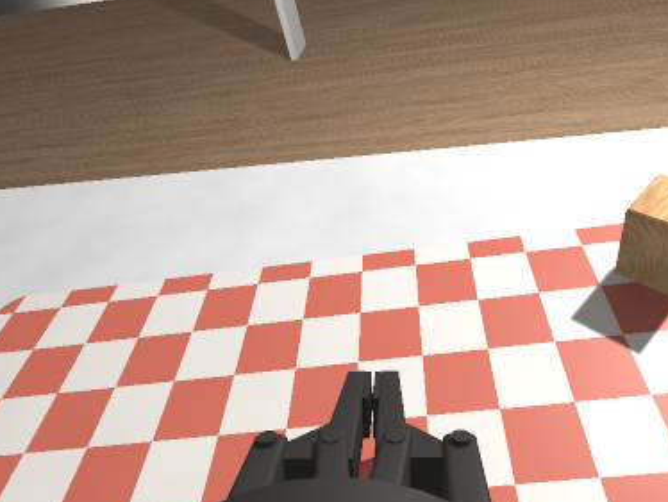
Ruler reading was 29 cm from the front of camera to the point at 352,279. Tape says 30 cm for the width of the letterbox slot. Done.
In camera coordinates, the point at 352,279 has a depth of 29 cm.
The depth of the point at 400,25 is 241.6 cm.
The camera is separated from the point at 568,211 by 29 cm.
